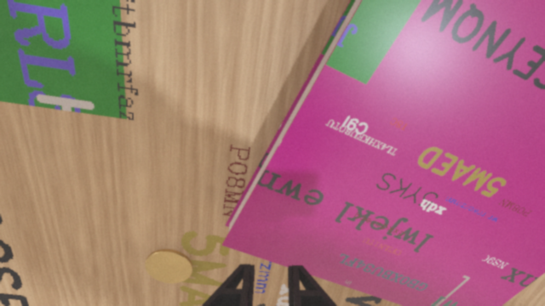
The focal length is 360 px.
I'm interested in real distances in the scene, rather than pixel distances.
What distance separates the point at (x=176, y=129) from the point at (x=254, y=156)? My estimate is 3.3 centimetres.
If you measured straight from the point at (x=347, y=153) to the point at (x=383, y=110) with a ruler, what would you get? Close to 2.1 centimetres.
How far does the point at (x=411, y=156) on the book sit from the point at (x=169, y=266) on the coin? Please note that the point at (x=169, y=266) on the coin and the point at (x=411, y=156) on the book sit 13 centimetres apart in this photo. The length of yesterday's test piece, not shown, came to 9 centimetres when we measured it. 13 centimetres, as you mentioned.
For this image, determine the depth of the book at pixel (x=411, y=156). The depth is 13.6 centimetres.
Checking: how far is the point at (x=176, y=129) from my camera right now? 14.5 centimetres.
